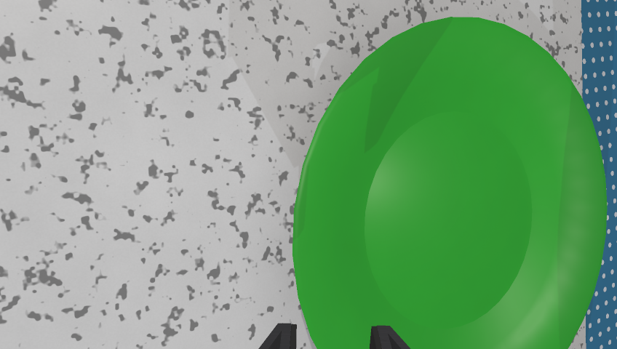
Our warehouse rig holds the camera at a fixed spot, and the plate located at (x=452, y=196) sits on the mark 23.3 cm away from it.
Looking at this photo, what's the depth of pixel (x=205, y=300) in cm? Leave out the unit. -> 18
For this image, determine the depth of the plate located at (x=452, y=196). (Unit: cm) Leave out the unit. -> 23.3
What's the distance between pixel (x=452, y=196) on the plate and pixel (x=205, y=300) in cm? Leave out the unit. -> 15.3
